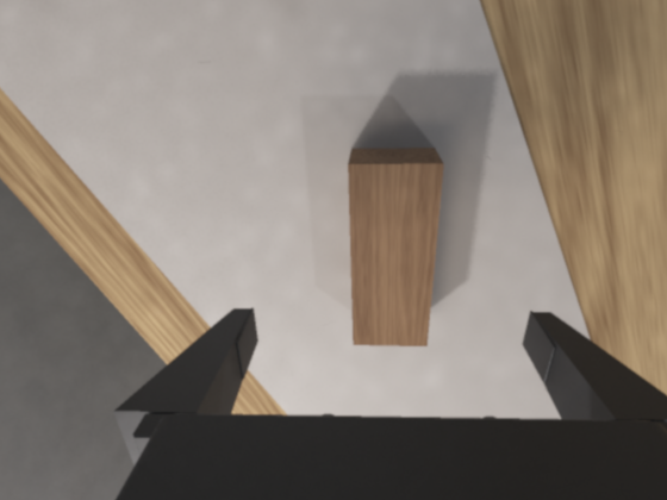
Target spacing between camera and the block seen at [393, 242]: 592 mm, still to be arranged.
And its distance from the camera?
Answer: 202 mm
